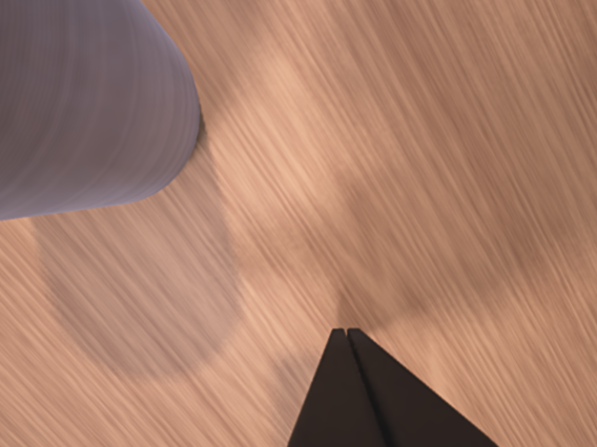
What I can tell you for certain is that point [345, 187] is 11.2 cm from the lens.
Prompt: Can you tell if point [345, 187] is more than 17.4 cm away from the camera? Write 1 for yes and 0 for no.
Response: 0

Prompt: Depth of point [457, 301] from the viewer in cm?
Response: 12.1 cm.

